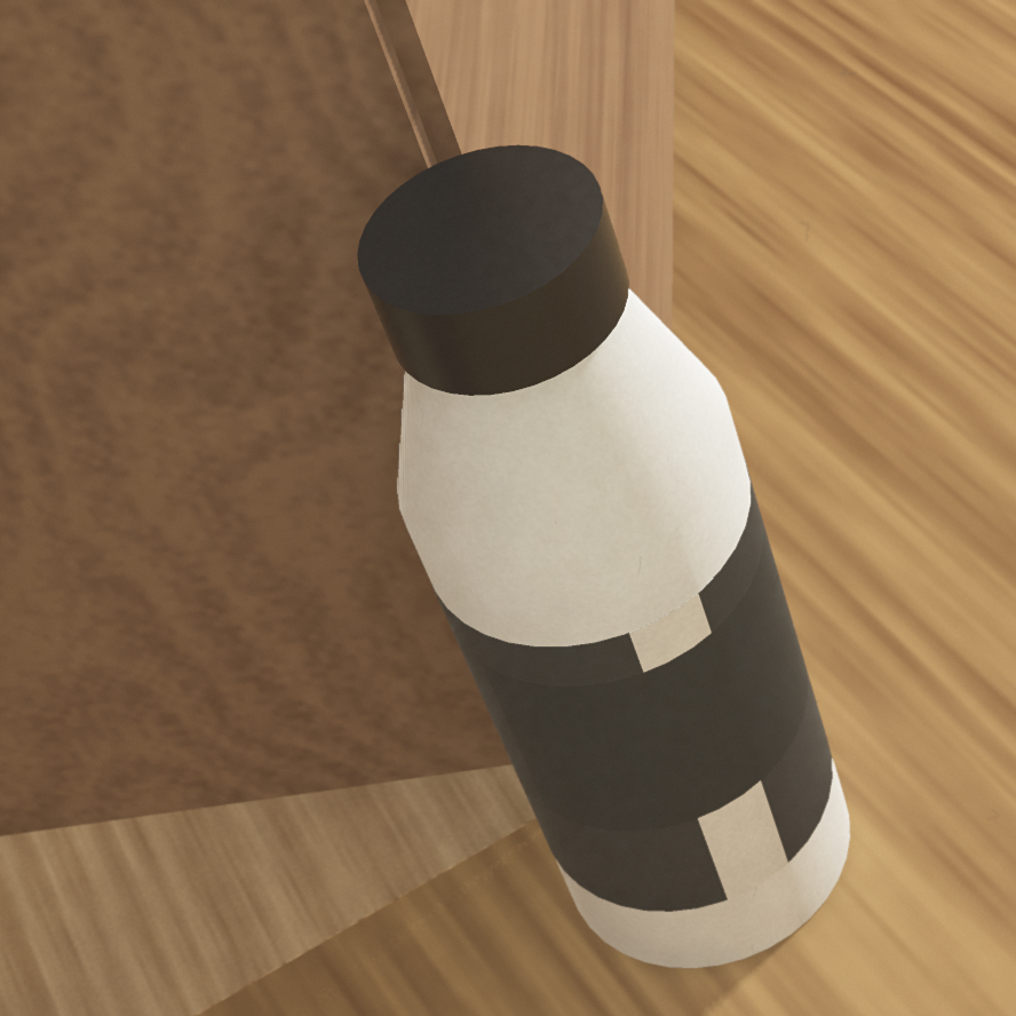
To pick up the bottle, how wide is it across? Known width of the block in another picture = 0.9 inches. Roughly 1.7 inches.
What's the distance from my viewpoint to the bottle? About 11.9 inches from the camera.
